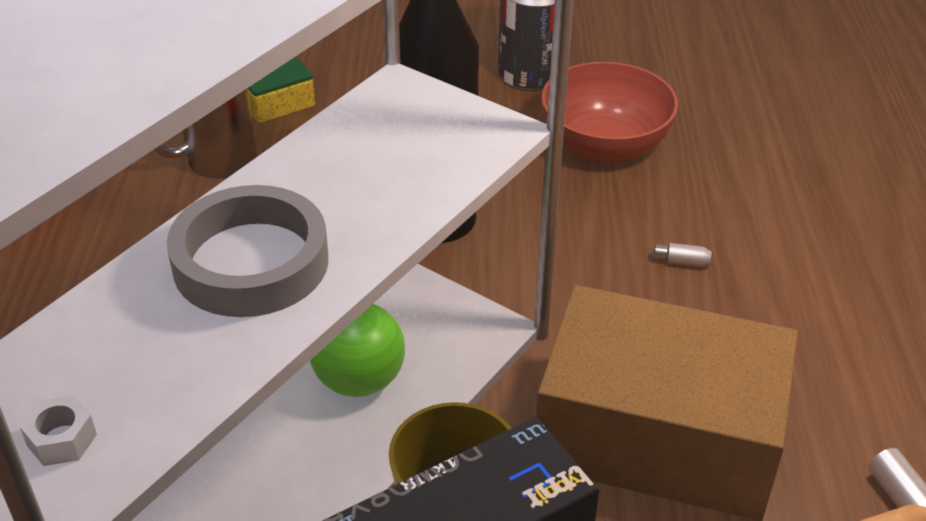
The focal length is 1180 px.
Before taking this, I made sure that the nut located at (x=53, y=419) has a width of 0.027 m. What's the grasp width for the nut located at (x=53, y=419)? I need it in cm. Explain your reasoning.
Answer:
Actual size = 2.7 cm (given)
There's nothing to calculate: the width is 2.7 cm.
